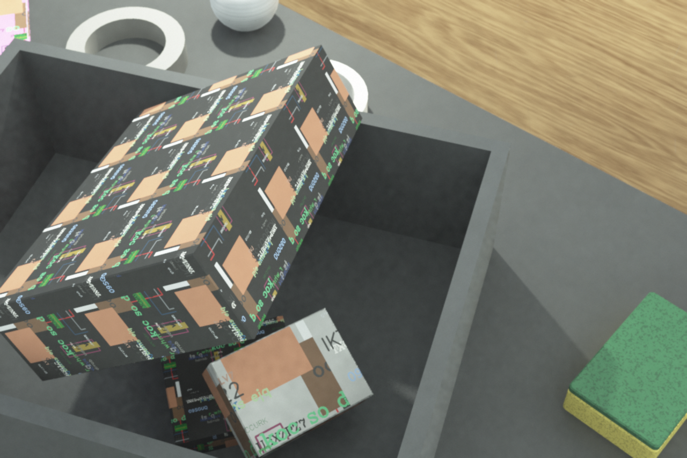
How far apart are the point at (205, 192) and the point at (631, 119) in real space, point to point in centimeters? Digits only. 81.7
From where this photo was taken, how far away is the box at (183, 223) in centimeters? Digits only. 54.6
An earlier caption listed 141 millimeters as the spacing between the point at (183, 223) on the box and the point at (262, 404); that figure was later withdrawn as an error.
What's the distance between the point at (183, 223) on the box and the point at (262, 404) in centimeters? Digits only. 15.1
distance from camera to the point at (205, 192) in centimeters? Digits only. 56.6
